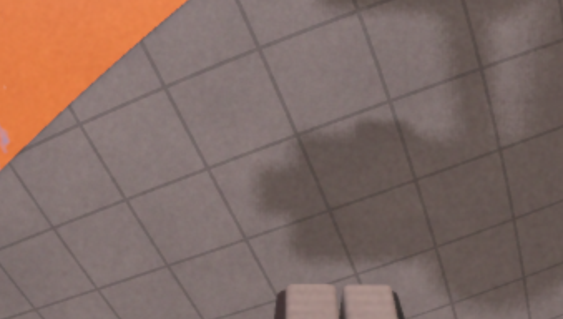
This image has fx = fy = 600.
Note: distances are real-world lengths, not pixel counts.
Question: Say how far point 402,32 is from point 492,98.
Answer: About 1.6 inches.

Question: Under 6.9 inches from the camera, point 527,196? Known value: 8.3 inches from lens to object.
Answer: No.

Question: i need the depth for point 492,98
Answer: About 7.5 inches.

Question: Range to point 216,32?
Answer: About 7 inches.

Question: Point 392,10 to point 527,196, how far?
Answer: About 3.5 inches.

